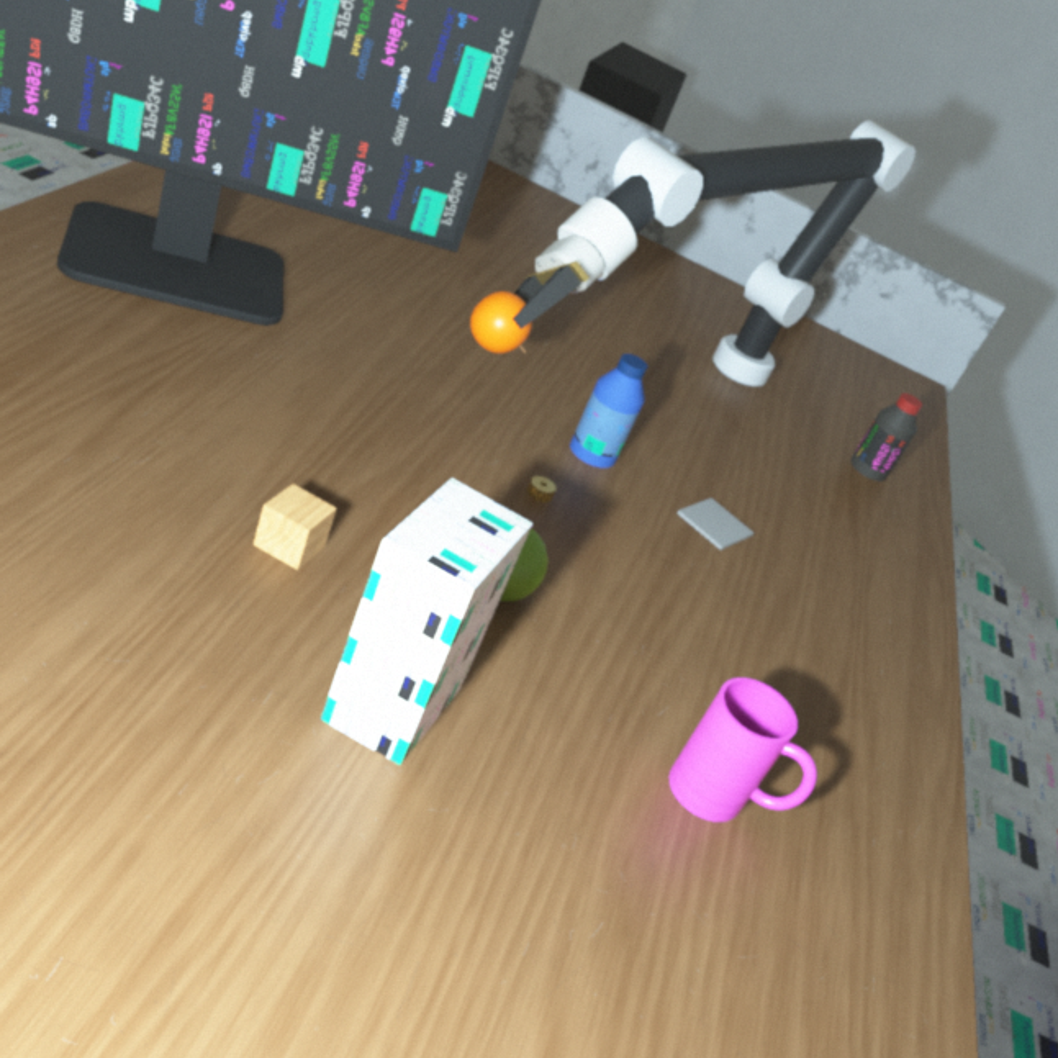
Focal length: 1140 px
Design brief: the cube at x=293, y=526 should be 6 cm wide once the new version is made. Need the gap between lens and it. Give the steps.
True size ≈ 5.8 cm
Opposite edges: (264, 509), (325, 543)
Size in pixels = √((325 - 264)² + (543 - 509)²) = 70 px
Depth = focal length × true size / size in pixels = 1140 × 5.8 / 70 = 94.5 cm
